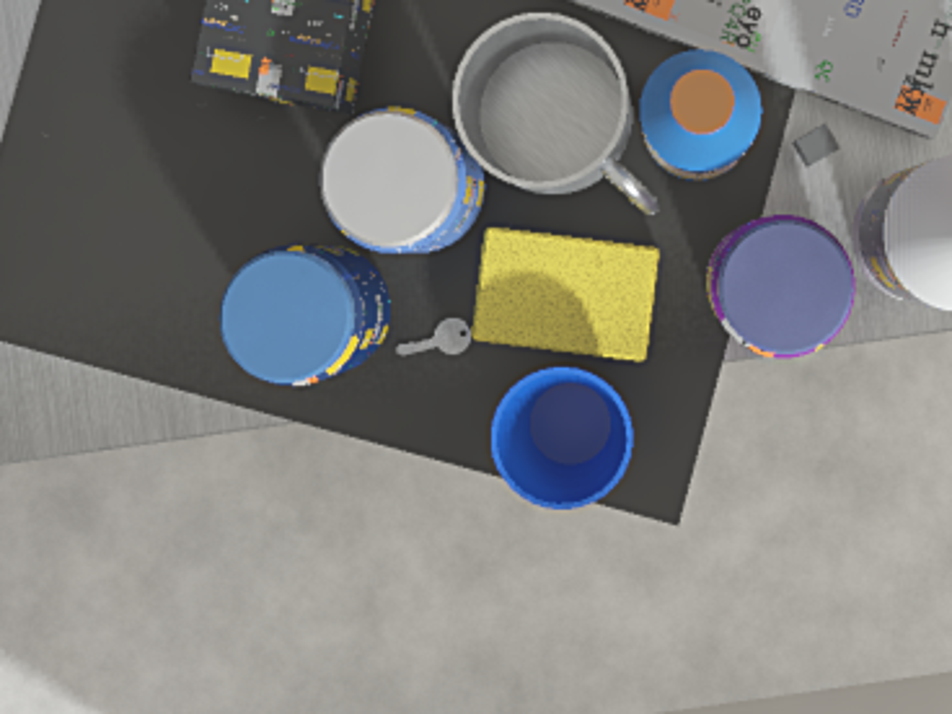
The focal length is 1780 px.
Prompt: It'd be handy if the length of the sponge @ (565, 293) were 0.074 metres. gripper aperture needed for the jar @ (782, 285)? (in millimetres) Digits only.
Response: 68

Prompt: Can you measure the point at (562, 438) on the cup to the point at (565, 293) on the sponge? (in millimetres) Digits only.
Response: 89

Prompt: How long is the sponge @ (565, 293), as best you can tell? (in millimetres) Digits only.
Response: 93

